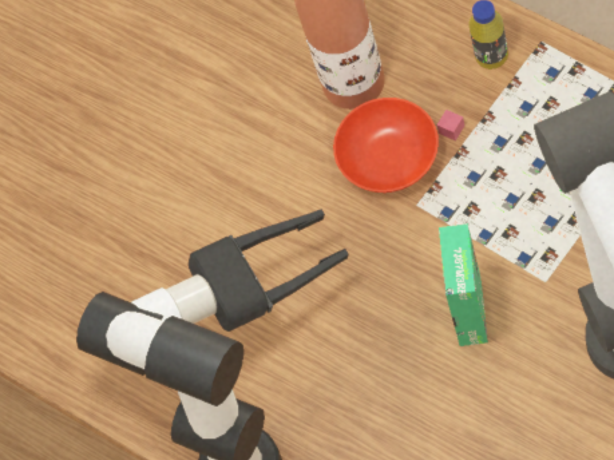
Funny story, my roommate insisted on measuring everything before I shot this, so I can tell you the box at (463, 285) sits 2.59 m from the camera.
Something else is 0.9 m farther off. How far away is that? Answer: 3.49 m
